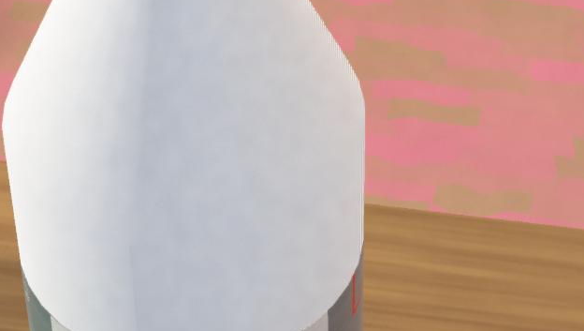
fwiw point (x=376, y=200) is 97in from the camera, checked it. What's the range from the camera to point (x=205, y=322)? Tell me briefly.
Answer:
The depth is 25.7in.
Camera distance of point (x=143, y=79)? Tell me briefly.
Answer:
It's 24.2in away.
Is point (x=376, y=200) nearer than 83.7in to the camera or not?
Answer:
no
